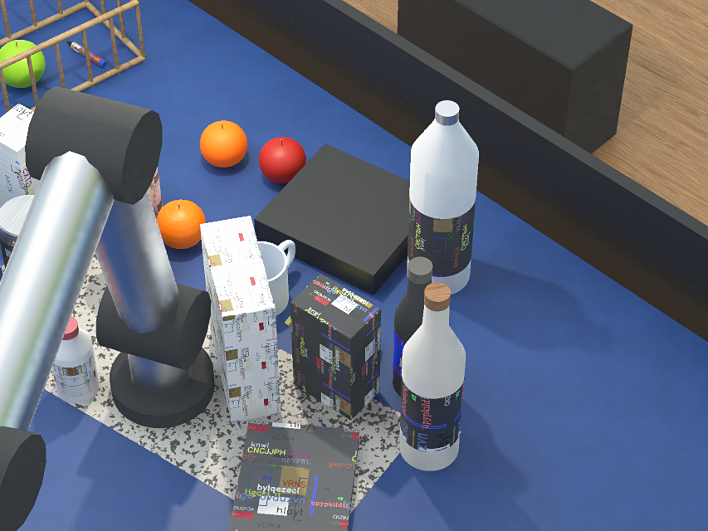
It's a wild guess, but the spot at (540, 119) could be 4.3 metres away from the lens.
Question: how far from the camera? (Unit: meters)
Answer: 3.41 metres

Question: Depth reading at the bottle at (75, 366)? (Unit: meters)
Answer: 2.19 metres

